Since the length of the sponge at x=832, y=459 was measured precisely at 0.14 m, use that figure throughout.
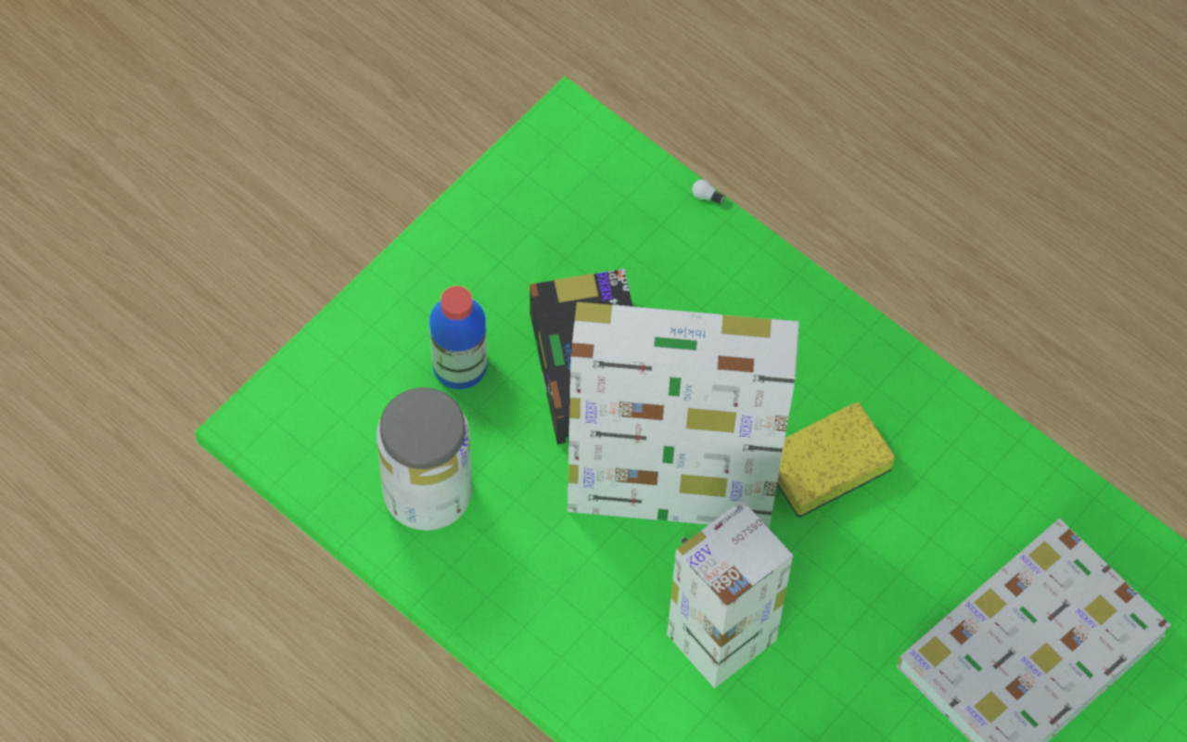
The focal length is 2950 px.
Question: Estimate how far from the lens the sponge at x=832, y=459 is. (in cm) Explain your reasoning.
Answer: True size = 14.0 cm (given)
Edges: (778, 485), (879, 433)
Size in pixels = sqrt((879 - 778)^2 + (485 - 433)^2) = 114 px
Distance = focal length * true size / size in pixels = 2950 * 14.0 / 114 = 362.3 cm
